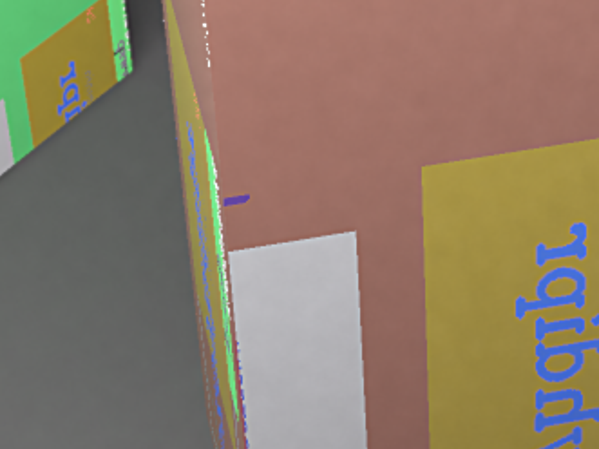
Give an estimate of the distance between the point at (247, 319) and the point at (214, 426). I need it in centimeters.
7.7
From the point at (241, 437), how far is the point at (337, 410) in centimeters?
1.5
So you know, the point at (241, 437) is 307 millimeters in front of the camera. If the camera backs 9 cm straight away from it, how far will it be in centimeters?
39.7
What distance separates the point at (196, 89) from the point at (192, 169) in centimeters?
3.1
